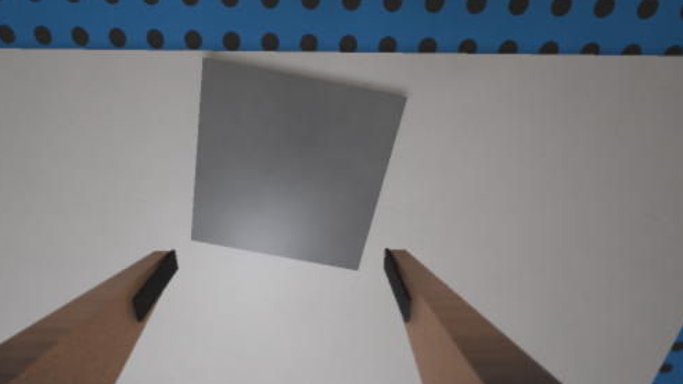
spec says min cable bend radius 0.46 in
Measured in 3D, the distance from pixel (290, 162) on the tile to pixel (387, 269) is 4 in.
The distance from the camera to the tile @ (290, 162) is 7 in.
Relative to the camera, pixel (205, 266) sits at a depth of 8 in.
